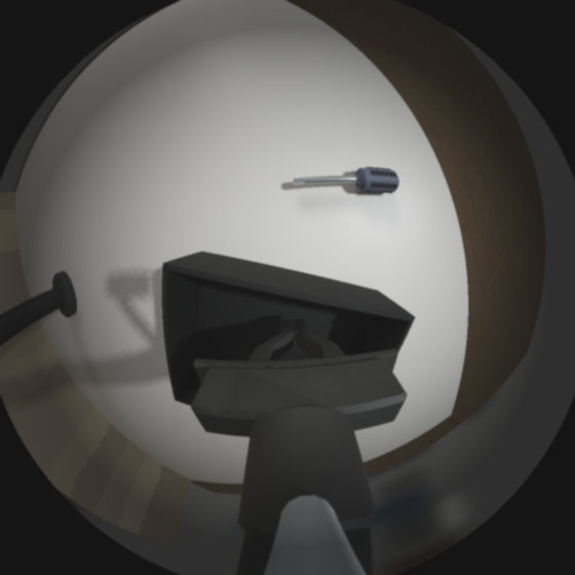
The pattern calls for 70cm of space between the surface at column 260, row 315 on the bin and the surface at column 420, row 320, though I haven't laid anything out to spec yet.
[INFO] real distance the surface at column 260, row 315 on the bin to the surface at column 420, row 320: 21cm
